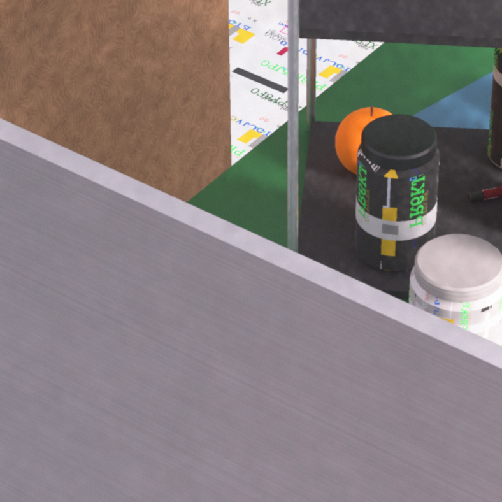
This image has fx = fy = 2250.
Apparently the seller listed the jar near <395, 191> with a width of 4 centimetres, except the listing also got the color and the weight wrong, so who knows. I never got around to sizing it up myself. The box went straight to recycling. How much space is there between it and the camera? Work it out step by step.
True size ~ 7.0 cm
Endpoints: (356, 191), (437, 194)
Size in the image = sqrt((437 - 356)**2 + (194 - 191)**2) = 81 px
Distance from the camera = focal length * true size / size in the image = 2250 * 7.0 / 81 = 194.4 cm
